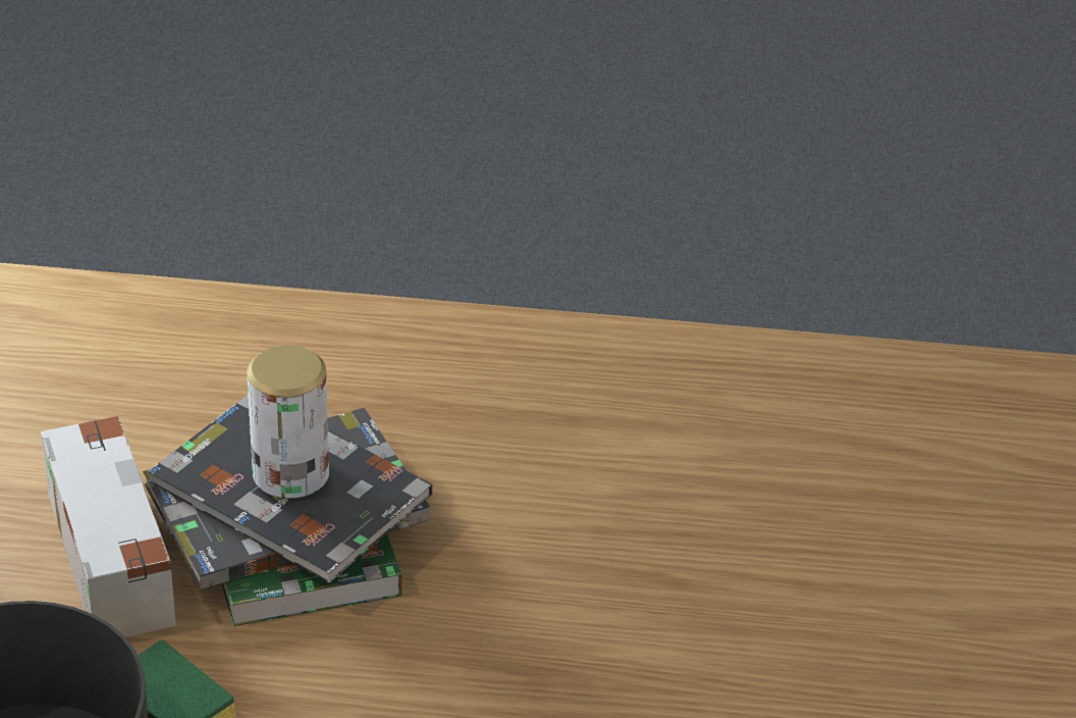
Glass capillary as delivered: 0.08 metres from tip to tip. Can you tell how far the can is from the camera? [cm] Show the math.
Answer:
Real size ≈ 13.2 cm
Edge pixels: (285, 346), (293, 498)
Size in pixels = √((293 - 285)² + (498 - 346)²) = 152 px
Focal length ≈ 2530 px
Depth = focal length × real size / size in pixels = 2530 × 13.2 / 152 = 219.7 cm
